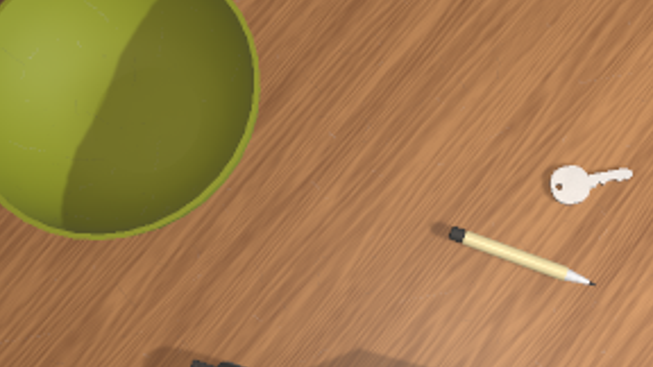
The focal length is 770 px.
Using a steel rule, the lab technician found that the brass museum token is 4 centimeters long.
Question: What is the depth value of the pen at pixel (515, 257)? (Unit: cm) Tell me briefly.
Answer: Approximately 42 centimeters.

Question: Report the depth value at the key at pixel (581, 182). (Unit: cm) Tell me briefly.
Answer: 43 centimeters or so.

